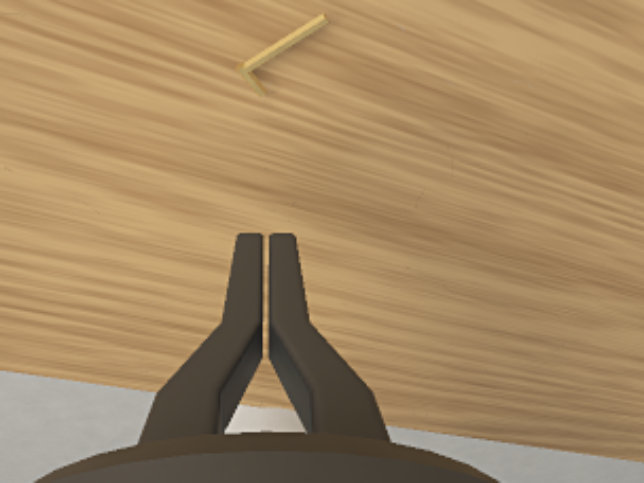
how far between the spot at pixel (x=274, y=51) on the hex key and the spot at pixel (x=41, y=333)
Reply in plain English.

The direct distance between the spot at pixel (x=274, y=51) on the hex key and the spot at pixel (x=41, y=333) works out to 19.4 centimeters.

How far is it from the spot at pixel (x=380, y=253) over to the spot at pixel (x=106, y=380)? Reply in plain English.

The 3D distance between the spot at pixel (x=380, y=253) and the spot at pixel (x=106, y=380) comes to 16.9 centimeters.

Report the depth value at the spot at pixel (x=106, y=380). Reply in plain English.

The distance from the camera to the spot at pixel (x=106, y=380) is 34.6 centimeters.

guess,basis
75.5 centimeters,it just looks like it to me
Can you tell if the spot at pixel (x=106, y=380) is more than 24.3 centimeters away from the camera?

yes

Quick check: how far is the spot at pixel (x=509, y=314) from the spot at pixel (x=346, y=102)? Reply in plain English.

The vector from the spot at pixel (x=509, y=314) to the spot at pixel (x=346, y=102) has a length of 17.1 centimeters.

